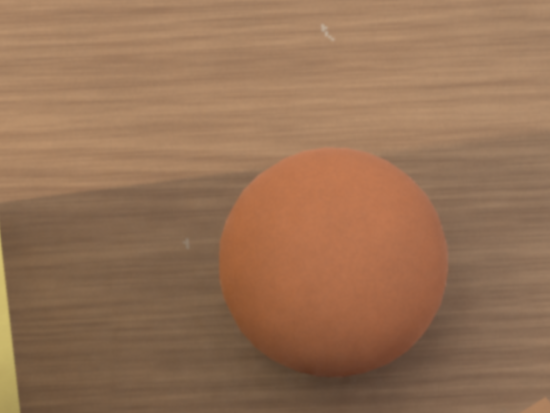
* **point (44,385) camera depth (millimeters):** 570
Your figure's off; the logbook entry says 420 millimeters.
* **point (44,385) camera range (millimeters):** 420
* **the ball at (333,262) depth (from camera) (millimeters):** 397
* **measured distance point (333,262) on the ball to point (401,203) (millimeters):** 13
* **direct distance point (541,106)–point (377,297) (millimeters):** 60
